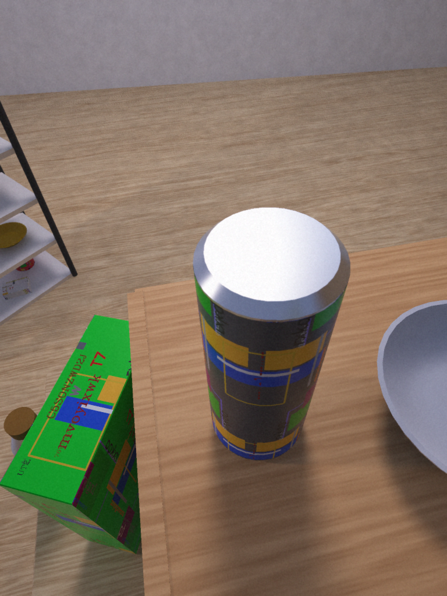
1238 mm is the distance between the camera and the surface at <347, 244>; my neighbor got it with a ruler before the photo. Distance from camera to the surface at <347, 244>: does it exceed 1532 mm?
no
